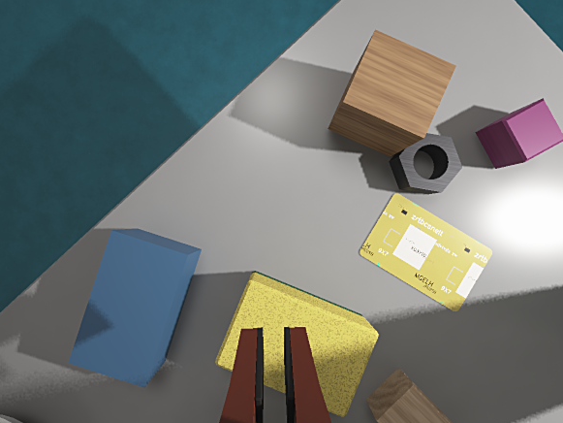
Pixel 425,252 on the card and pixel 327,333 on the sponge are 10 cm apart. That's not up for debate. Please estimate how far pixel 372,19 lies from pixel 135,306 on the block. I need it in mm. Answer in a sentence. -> I get 264 millimetres.
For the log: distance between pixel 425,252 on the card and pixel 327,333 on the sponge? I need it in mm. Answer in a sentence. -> That's given as 100 millimetres.
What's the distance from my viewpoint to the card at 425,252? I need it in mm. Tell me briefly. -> 241 millimetres.
